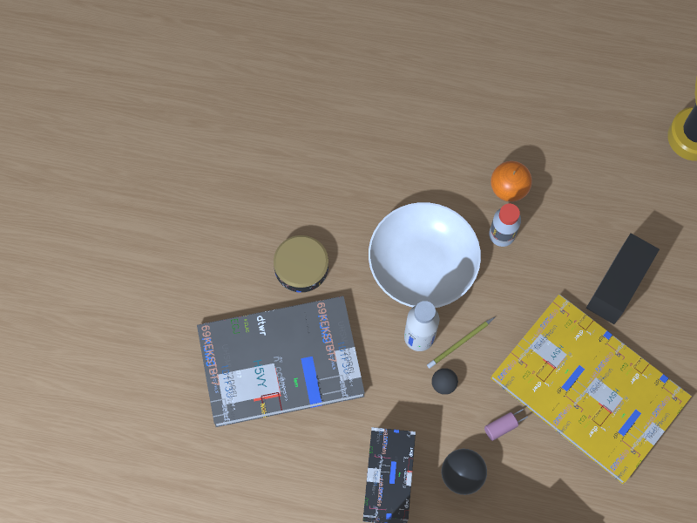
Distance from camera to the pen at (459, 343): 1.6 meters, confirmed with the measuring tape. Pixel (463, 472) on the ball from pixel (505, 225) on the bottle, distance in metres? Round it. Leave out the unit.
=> 0.3
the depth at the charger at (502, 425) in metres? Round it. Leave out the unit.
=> 1.5
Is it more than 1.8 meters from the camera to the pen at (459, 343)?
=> No.
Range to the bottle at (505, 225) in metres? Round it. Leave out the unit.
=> 1.6
